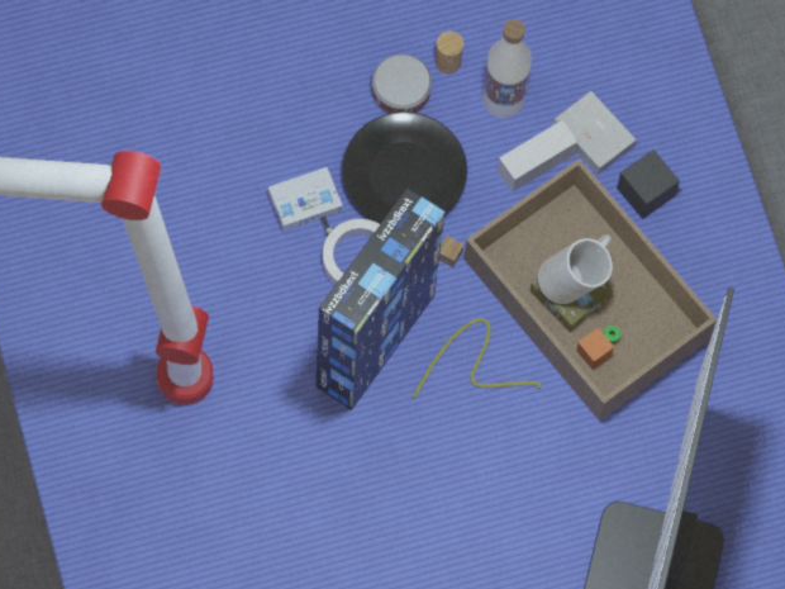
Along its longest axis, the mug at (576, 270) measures 0.1 m.
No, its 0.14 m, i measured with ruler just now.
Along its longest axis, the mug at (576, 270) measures 0.14 m.
